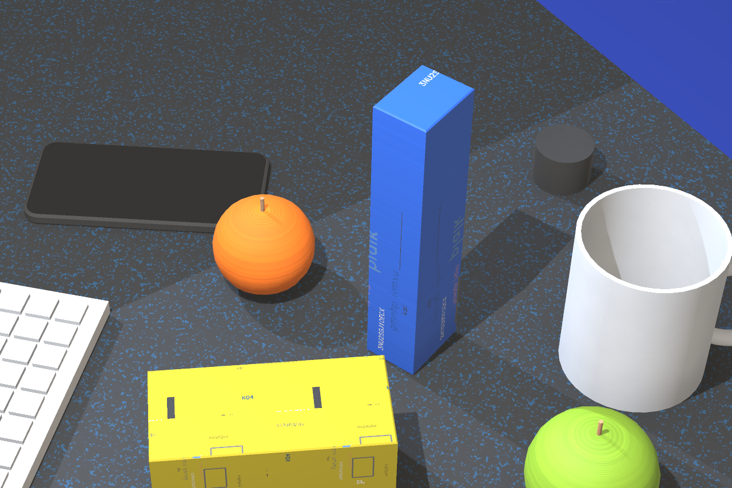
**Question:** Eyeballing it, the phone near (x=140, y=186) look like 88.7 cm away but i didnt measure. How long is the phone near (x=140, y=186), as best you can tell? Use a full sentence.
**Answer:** The overall length of the phone near (x=140, y=186) works out to 15.7 cm.

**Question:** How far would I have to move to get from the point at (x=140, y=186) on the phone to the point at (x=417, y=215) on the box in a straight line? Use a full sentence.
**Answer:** The segment joining the point at (x=140, y=186) on the phone and the point at (x=417, y=215) on the box has a length of 26.7 cm.

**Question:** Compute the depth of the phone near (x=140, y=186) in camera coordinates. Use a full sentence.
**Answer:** The range from the camera to the phone near (x=140, y=186) is 111.2 cm.

